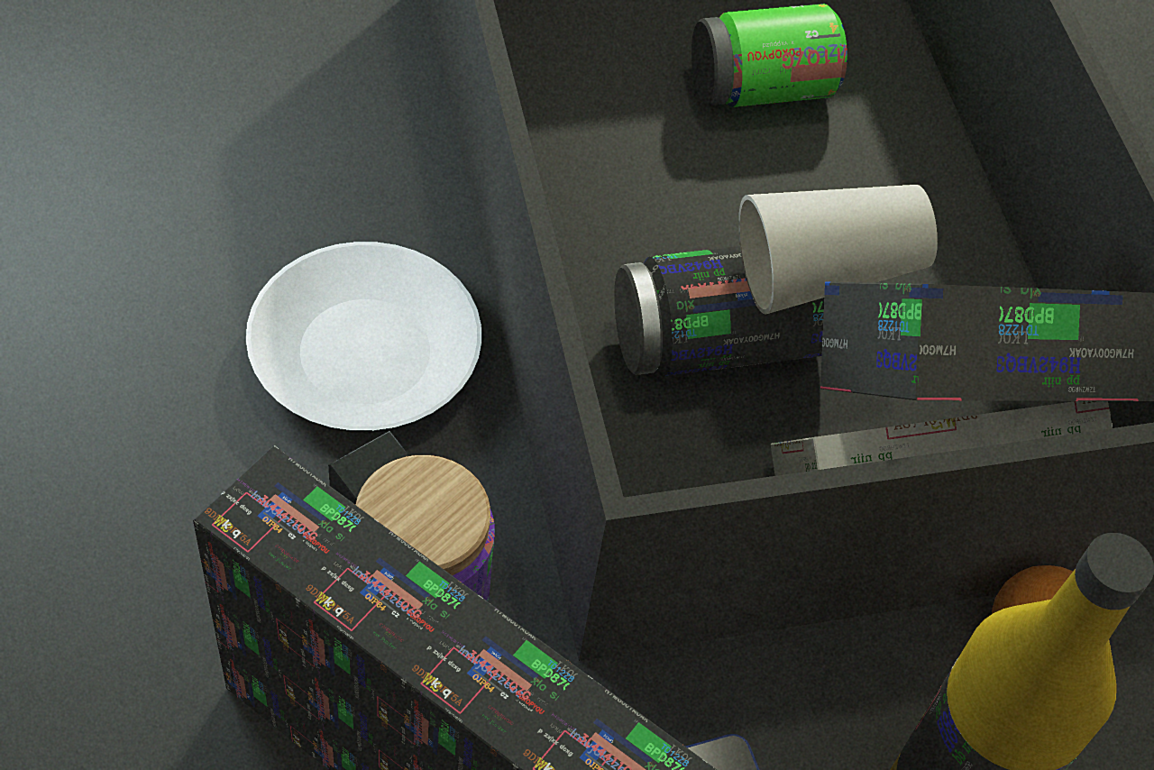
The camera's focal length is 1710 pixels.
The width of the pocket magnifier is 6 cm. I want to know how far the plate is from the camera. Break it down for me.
Actual size ≈ 15.4 cm
Endpoints: (246, 335), (480, 335)
Apparent size = 480 − 246 = 234 px
Distance = focal length × actual size / apparent size = 1710 × 15.4 / 234 = 112.5 cm
